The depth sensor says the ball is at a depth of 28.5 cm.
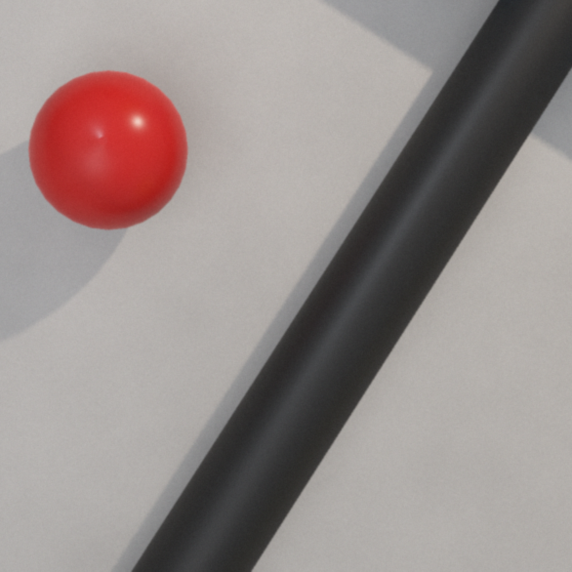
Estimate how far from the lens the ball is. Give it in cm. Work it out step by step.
Depth = 28.5 cm (as stated)
There's nothing to calculate: the depth is 28.5 cm.
